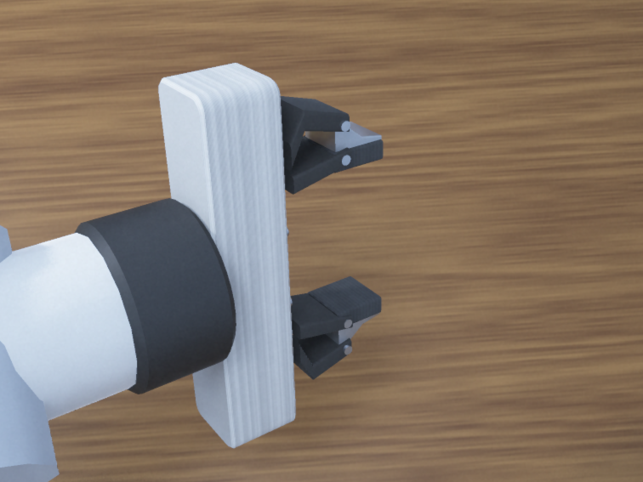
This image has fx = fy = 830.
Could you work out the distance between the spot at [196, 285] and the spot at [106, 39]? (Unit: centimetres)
36.8cm

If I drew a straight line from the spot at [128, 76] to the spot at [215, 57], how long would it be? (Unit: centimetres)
6.4cm

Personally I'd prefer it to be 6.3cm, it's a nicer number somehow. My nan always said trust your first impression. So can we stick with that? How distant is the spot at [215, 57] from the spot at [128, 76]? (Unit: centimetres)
6.4cm

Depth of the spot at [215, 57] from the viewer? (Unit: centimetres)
61.4cm

